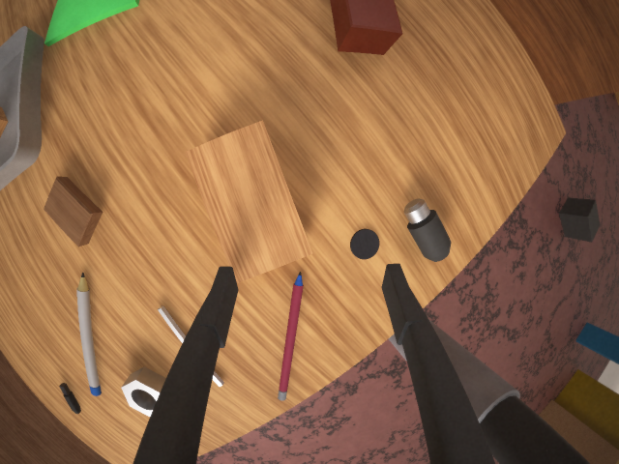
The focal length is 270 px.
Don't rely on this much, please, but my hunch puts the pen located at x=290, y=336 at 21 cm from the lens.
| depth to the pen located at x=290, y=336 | 18.5 cm. |
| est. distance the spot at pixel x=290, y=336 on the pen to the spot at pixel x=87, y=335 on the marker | 17.5 cm. |
